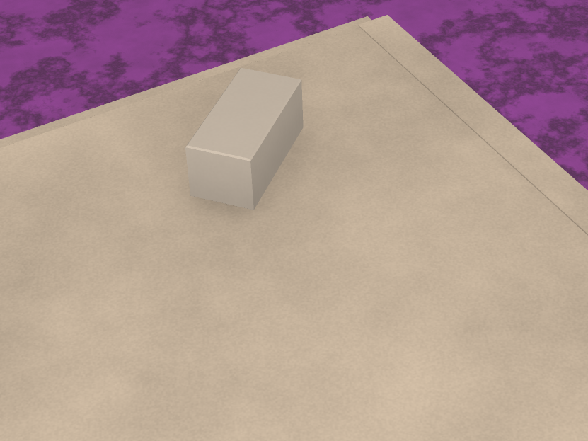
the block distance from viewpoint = 381 mm.
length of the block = 45 mm.
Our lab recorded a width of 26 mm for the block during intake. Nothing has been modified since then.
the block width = 26 mm.
